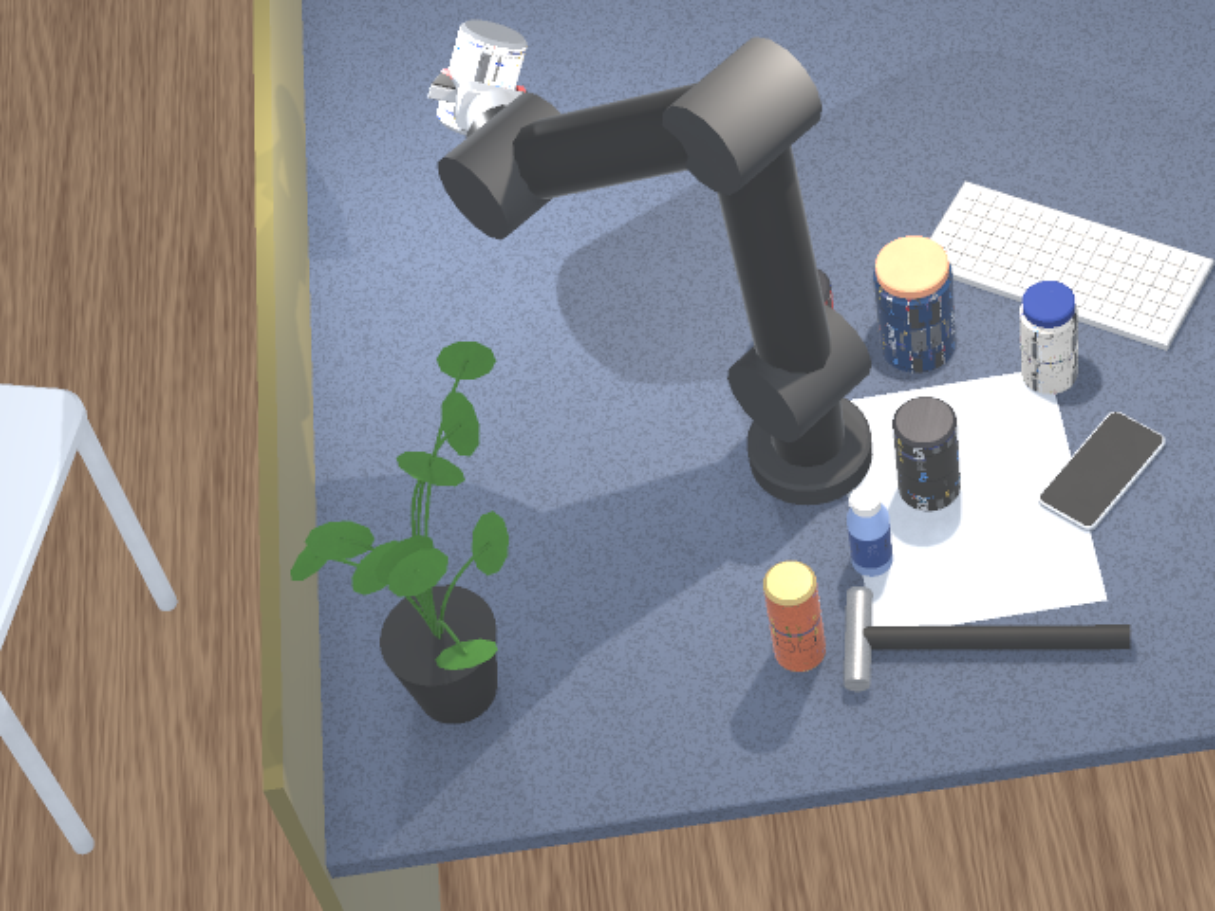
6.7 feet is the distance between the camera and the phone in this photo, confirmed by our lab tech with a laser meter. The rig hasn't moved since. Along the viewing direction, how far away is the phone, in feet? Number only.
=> 6.7
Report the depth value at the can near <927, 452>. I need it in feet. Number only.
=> 6.5
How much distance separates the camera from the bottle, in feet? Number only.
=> 6.5
